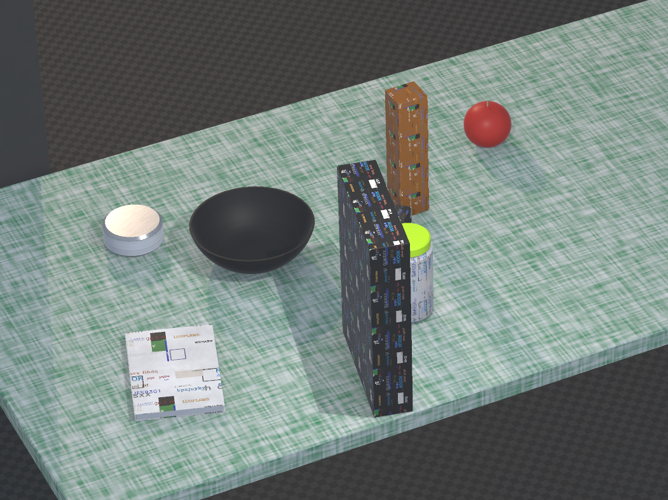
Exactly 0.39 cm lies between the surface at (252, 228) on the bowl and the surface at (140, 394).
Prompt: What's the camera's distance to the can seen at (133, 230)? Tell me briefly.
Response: The camera is 4.43 m from the can seen at (133, 230).

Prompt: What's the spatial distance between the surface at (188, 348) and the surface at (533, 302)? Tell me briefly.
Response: About 0.48 m, straight-line.

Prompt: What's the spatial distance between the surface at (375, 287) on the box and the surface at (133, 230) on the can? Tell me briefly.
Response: Somewhere around 0.54 m.

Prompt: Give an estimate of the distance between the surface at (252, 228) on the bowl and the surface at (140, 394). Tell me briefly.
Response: About 0.39 m, going by the photo. Is 0.39 cm a typo?

